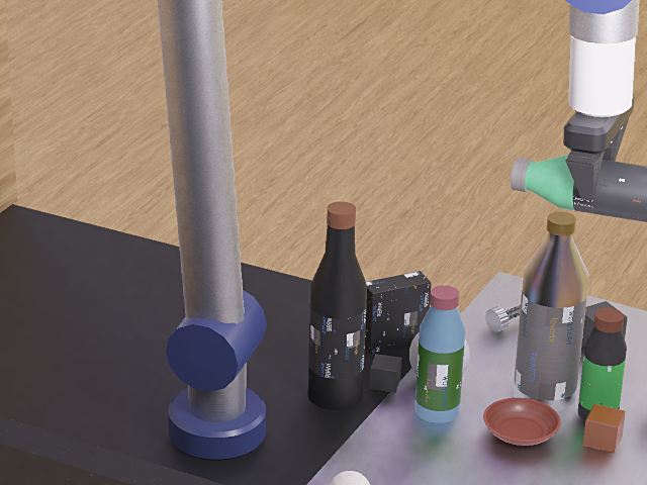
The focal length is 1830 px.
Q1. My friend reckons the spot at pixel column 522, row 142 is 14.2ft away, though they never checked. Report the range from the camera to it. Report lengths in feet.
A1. 15.5ft

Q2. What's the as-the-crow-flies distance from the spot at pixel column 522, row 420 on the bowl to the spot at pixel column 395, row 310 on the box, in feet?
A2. 0.7ft

